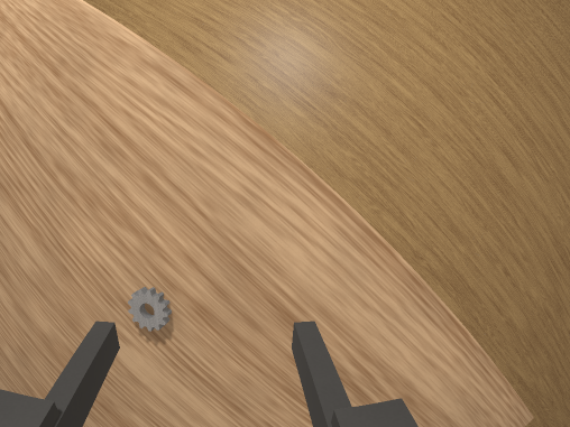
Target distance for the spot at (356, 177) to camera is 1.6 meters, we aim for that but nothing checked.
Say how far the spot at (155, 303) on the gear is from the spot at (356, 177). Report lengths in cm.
75.9 centimeters.
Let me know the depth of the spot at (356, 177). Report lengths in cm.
89.6 centimeters.
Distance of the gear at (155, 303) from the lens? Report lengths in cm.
21.6 centimeters.
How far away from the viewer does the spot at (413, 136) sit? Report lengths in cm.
87.1 centimeters.
